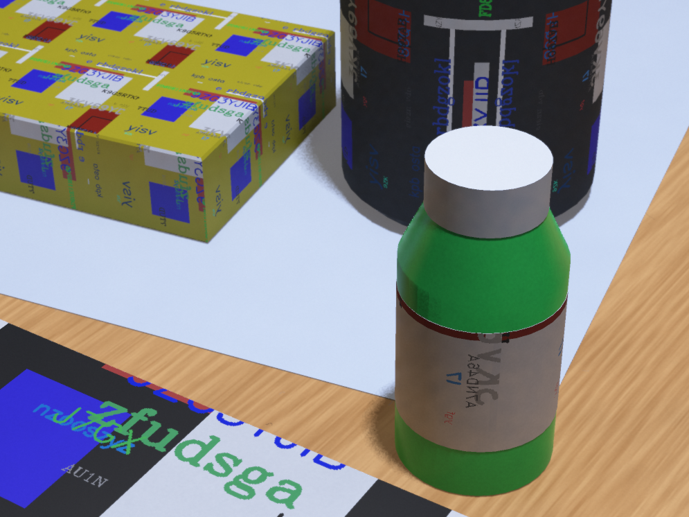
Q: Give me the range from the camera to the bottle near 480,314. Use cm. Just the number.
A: 34.7
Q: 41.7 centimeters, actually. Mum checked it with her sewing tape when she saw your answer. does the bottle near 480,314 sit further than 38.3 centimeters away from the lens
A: yes
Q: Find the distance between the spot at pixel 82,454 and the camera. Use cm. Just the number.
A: 38
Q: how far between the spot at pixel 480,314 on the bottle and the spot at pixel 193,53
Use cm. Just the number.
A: 25.3
